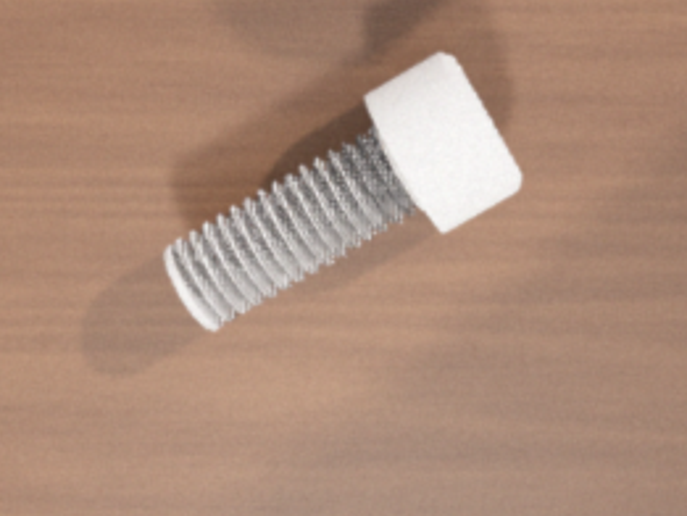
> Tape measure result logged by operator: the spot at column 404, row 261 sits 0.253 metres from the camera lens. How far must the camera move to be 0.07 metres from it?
0.183 metres
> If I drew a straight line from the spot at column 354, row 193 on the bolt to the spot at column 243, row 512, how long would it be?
approx. 0.069 metres
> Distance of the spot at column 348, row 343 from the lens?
approx. 0.257 metres
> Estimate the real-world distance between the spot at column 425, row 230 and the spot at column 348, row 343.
approx. 0.024 metres
